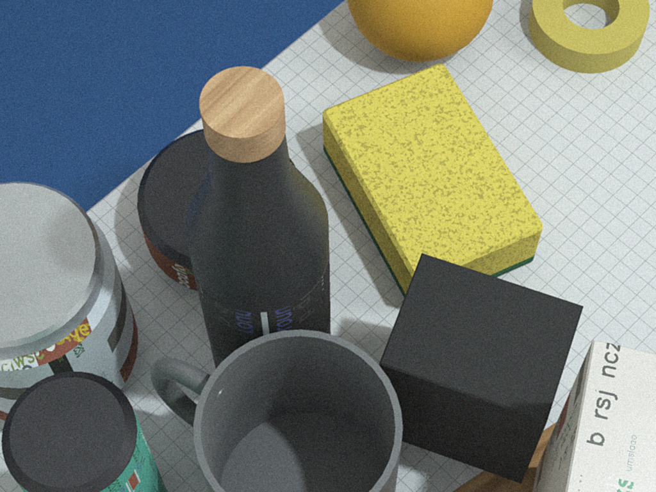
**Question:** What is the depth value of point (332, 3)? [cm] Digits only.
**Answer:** 167.4

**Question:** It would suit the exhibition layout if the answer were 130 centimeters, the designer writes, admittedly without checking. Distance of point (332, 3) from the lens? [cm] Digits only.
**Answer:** 167.4

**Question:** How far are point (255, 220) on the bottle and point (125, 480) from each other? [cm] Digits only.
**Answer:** 11.5

